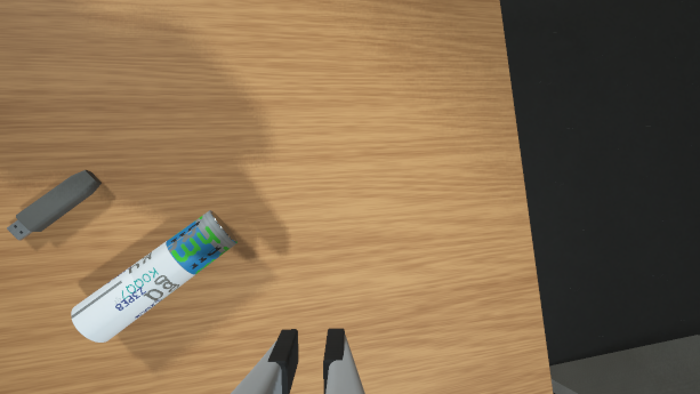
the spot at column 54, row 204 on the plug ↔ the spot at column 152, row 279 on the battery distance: 6cm
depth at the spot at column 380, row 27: 20cm
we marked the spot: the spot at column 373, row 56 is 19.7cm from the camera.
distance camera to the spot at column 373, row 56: 19.7cm
